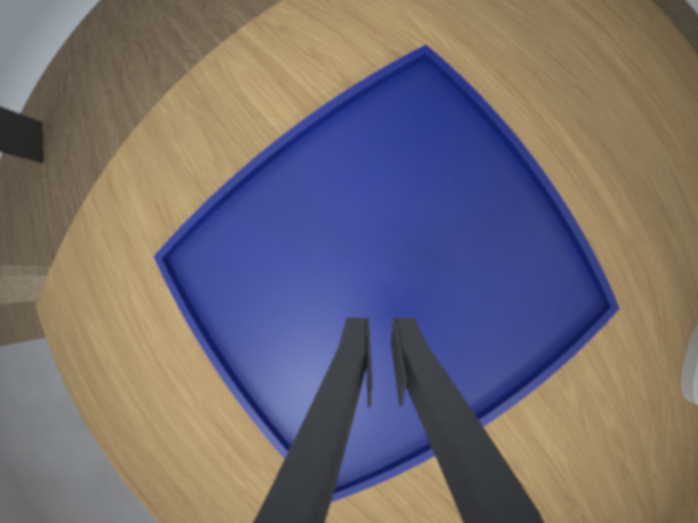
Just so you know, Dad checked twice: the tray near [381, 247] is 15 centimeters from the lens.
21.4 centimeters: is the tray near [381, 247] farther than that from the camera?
no

